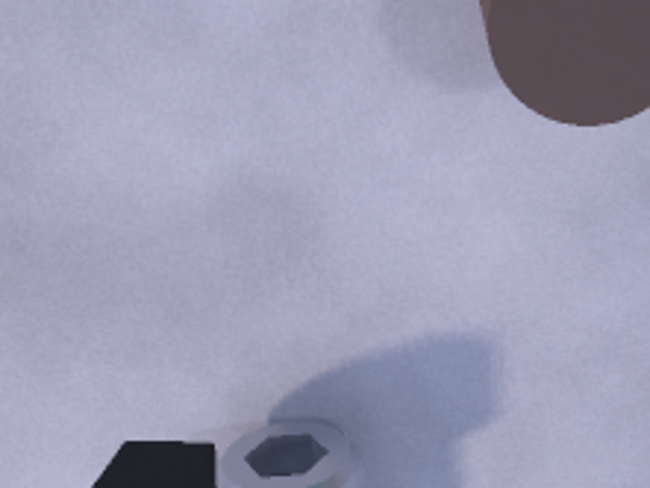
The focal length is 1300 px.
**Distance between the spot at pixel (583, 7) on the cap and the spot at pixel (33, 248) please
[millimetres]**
103 mm

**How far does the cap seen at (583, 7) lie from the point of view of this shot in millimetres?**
166 mm

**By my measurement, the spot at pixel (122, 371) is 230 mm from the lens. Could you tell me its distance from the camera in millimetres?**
230 mm

